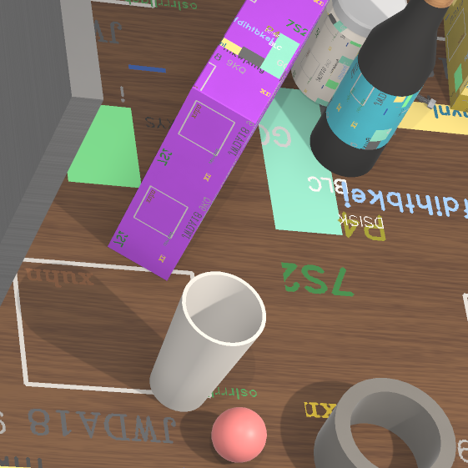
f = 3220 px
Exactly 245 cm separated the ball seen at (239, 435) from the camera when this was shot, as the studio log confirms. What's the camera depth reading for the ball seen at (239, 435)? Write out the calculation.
Depth = 245.0 cm, as given
Answer: 245.0 cm
